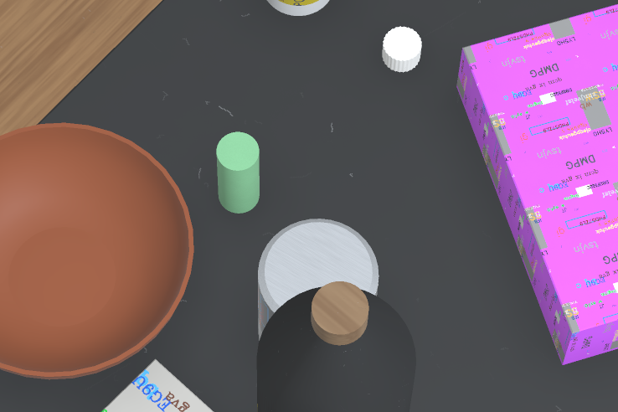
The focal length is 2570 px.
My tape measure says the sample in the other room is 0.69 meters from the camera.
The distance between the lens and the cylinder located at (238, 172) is 1.6 meters.
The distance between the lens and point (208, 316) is 1.7 meters.
